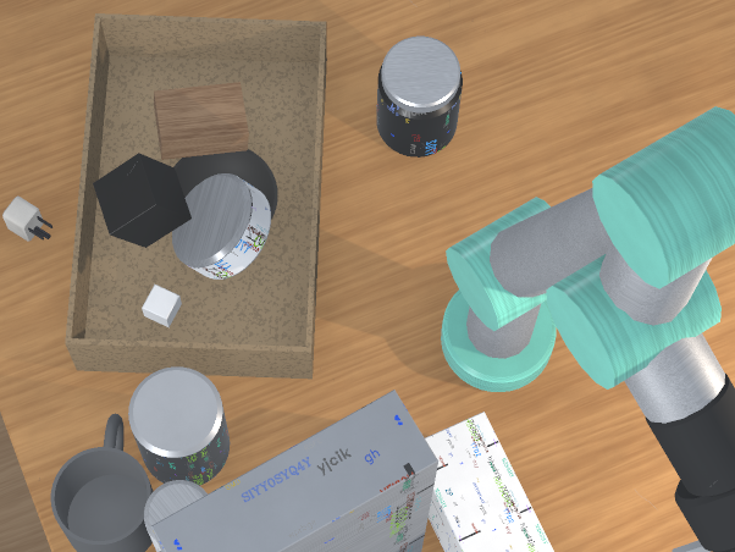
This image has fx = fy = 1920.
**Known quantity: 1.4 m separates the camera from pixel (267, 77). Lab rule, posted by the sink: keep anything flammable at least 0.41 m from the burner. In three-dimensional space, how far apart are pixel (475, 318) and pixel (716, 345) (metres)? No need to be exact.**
Approximately 0.2 m.

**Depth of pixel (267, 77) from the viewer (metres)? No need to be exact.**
1.4 m.

